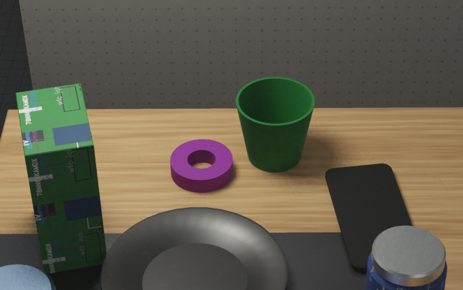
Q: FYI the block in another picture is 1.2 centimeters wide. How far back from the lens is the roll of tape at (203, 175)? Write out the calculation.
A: Actual size ≈ 6.9 cm
Opposite edges: (170, 166), (232, 166)
Apparent size = 232 - 170 = 62 px
Focal length ≈ 1160 px
Depth = focal length * actual size / apparent size = 1160 * 6.9 / 62 = 129.1 cm
